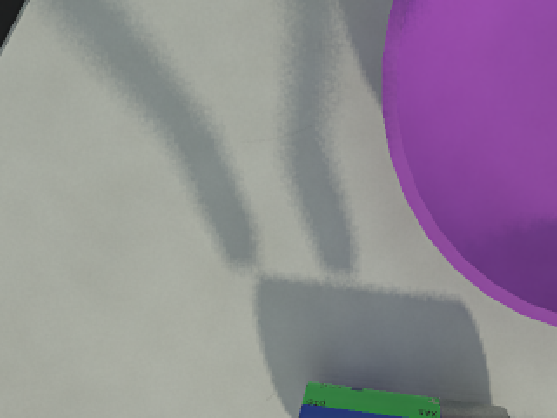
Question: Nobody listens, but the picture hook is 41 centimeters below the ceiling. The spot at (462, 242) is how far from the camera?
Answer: Around 12 centimeters

